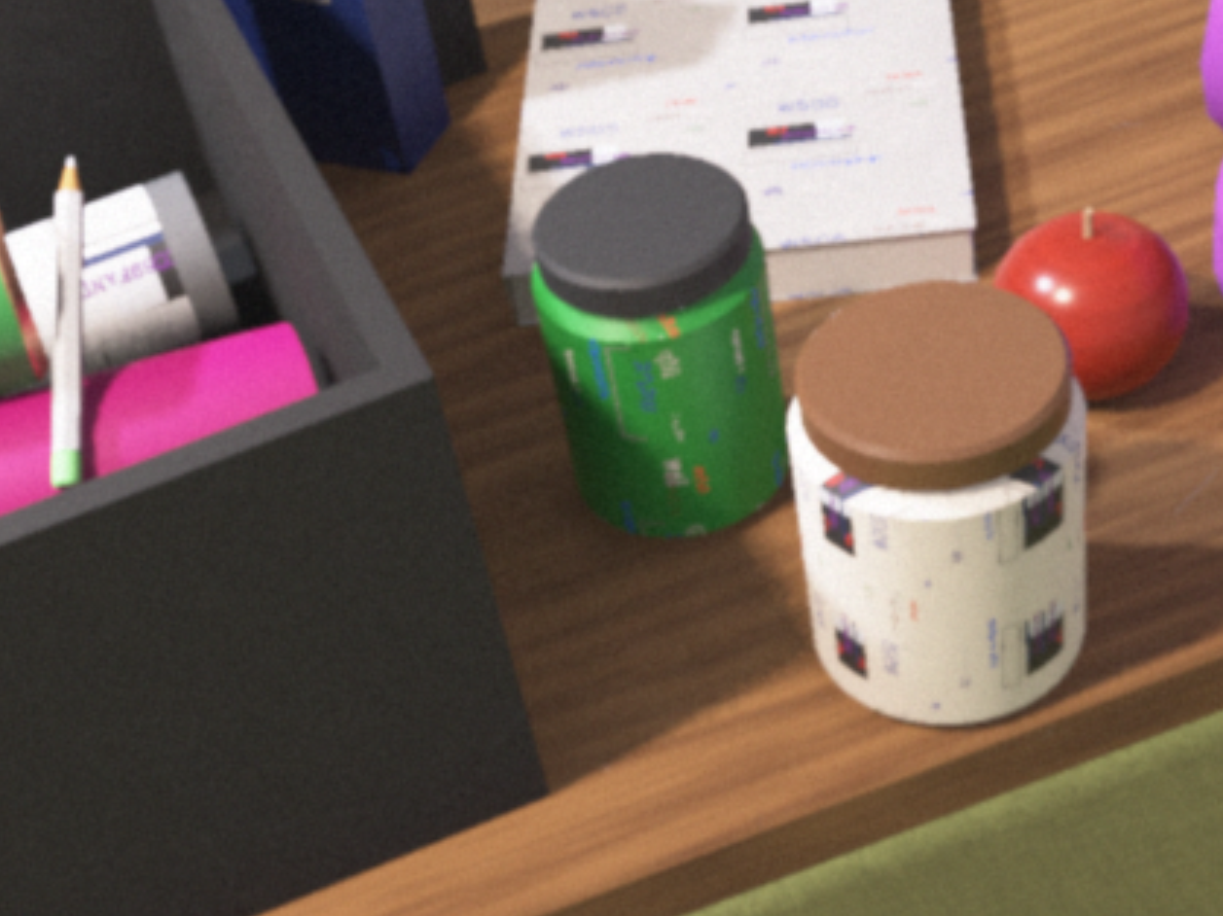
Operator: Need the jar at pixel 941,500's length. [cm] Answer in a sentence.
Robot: I make the jar at pixel 941,500 about 12.8 cm.
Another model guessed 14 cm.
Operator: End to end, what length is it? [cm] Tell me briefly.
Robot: Somewhere around 12.8 cm.
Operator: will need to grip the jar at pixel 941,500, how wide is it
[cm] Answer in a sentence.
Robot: I'd say 7.7 cm.
